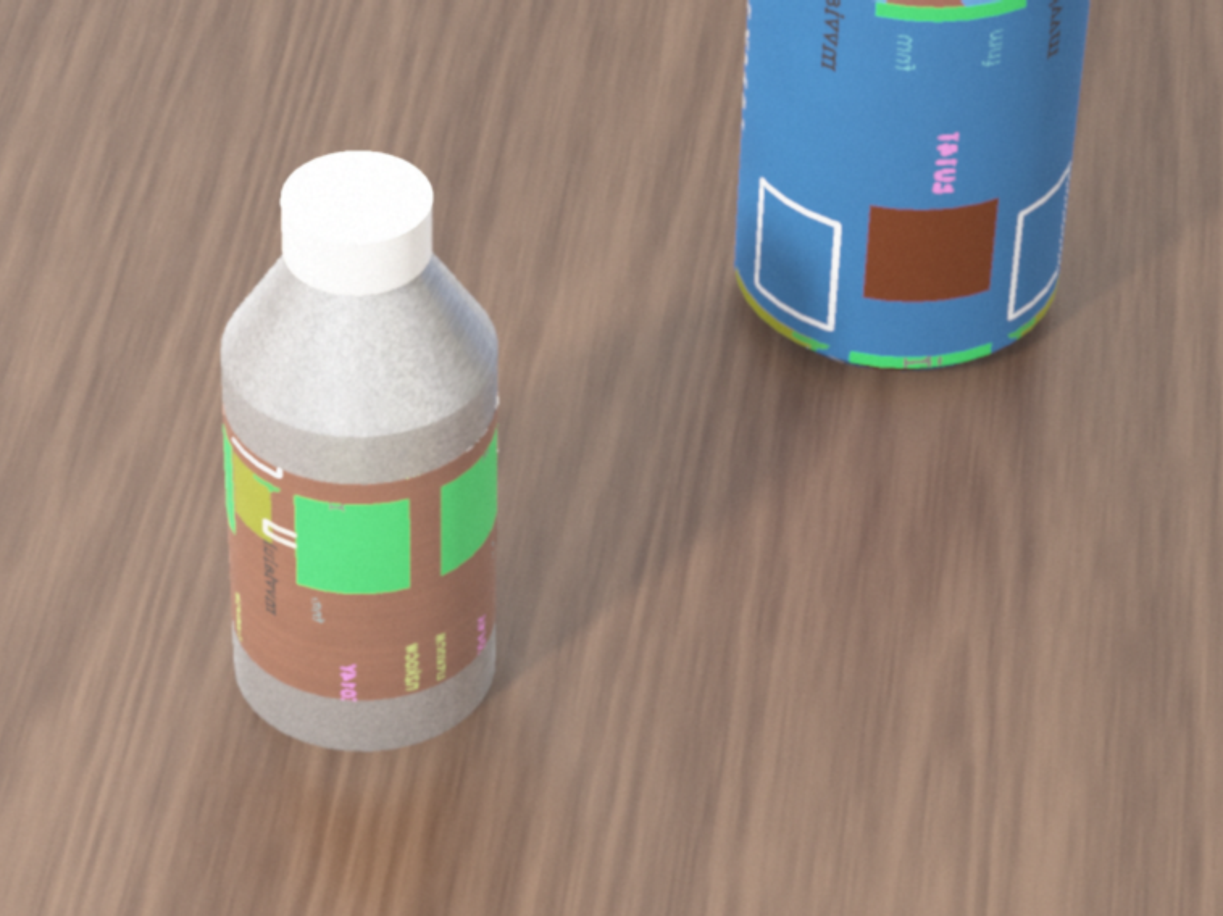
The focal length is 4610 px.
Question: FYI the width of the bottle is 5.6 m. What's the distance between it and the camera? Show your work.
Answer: 5.6 m can't be right, so I'll go by the picture.
Actual size ≈ 5.6 cm
Endpoints: (225, 451), (496, 451)
Size in pixels = 496 - 225 = 271 px
Depth = focal length × actual size / size in pixels = 4610 × 5.6 / 271 = 95.3 cm
